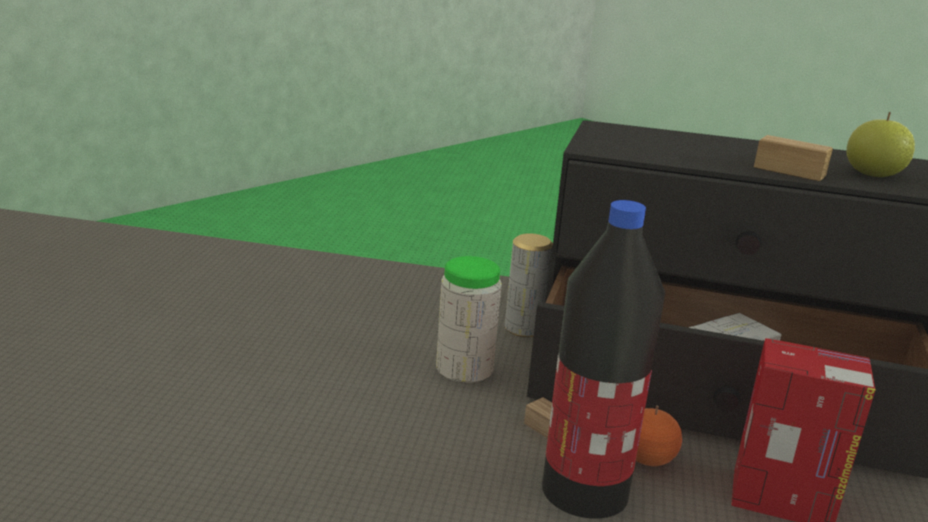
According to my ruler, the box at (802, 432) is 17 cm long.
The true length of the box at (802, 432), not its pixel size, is 17 cm.
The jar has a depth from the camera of 105 cm.
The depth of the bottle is 80 cm.
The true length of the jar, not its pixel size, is 15 cm.
